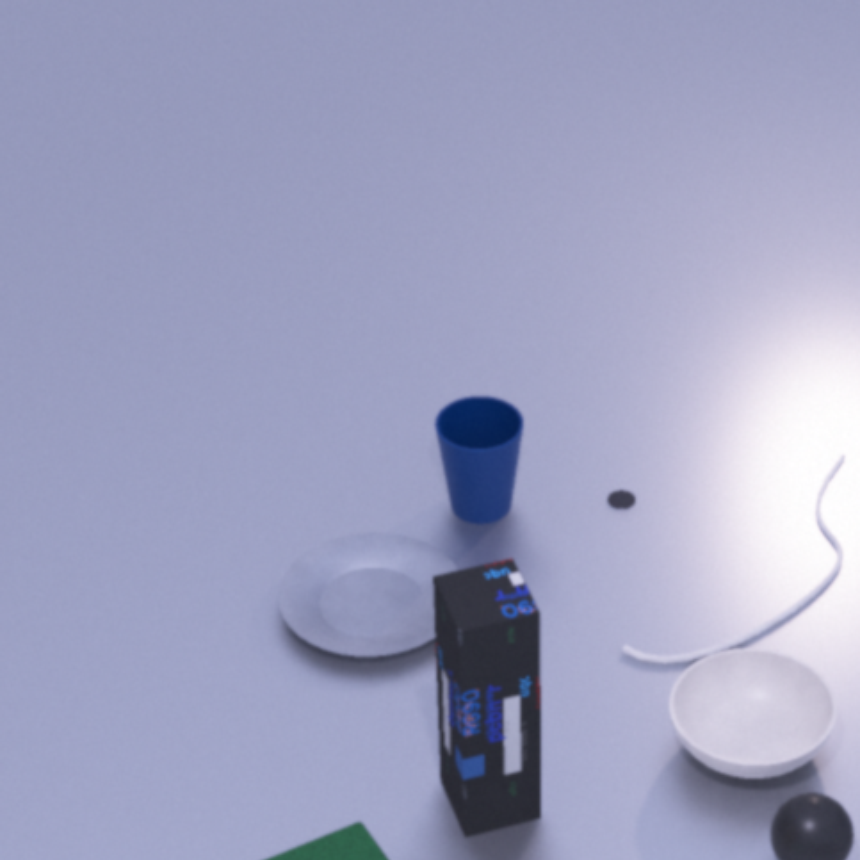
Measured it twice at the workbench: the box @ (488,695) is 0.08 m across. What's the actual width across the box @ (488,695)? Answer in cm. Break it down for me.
Physical size = 8.0 cm (as stated)
Answer: 8.0 cm
